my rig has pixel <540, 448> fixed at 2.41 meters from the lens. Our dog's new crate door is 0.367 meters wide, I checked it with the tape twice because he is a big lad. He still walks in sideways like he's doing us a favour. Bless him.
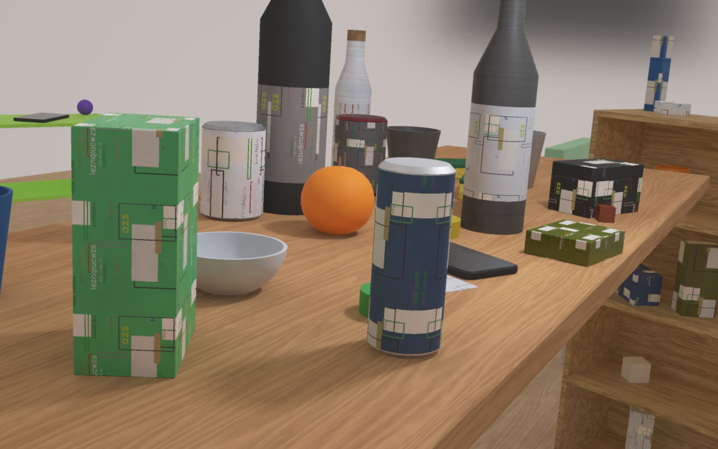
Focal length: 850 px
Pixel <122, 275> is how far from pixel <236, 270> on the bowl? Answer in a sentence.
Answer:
I get 0.168 meters.
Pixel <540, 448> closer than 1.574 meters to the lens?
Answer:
No.
